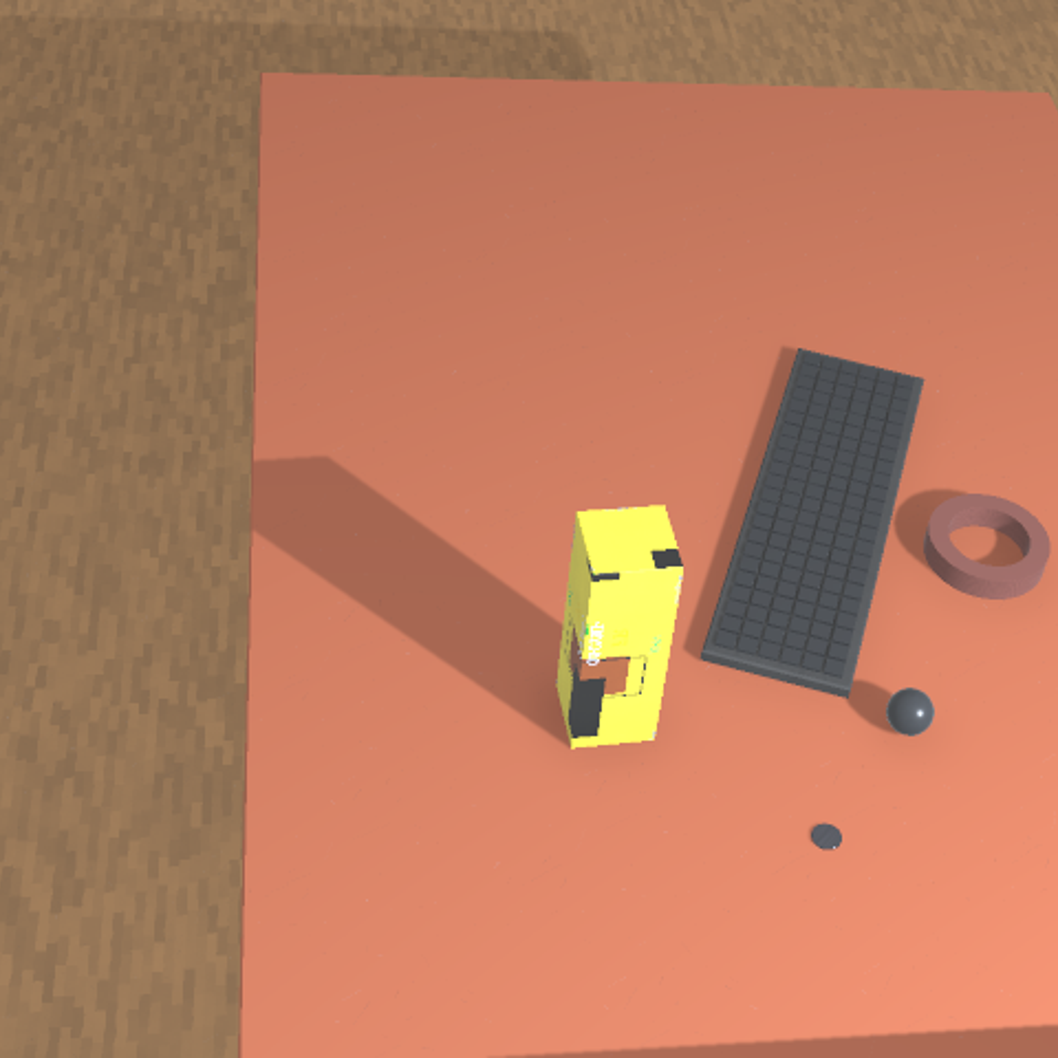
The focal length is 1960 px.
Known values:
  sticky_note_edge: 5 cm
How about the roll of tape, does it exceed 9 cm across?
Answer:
Yes
